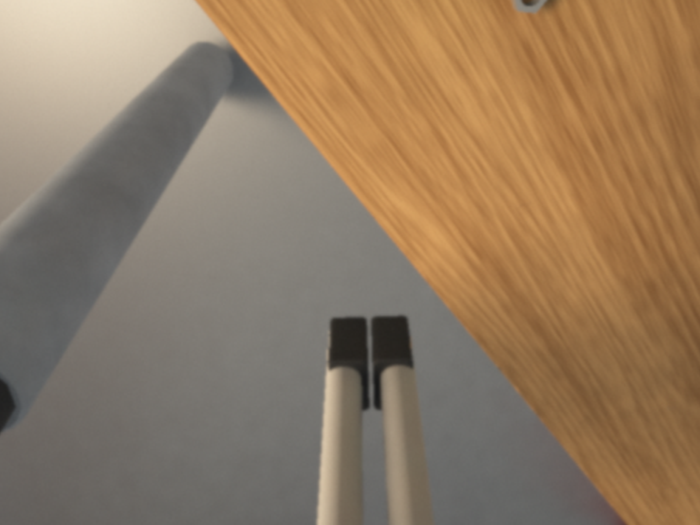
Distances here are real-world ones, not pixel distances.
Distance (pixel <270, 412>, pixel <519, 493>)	86.1cm
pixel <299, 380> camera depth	135.4cm
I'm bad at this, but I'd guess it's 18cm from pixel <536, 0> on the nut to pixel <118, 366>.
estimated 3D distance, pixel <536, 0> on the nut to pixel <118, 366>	134.3cm
